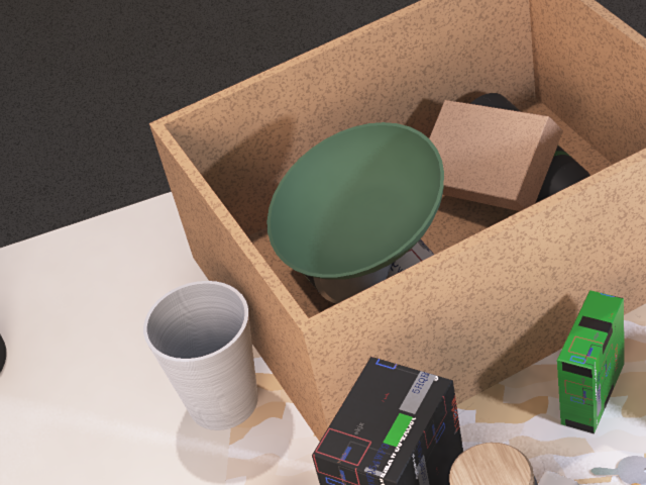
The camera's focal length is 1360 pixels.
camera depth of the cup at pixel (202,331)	1165 millimetres.
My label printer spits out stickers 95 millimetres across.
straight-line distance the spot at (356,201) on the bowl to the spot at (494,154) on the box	155 millimetres.
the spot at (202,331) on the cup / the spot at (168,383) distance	72 millimetres.
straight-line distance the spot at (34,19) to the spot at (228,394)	2187 millimetres.
